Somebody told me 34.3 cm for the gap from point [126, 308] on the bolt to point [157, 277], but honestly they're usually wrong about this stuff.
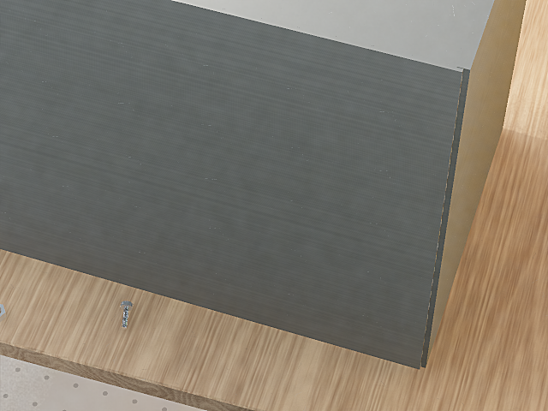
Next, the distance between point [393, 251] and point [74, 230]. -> 32.9 cm
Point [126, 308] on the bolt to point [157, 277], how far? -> 4.4 cm
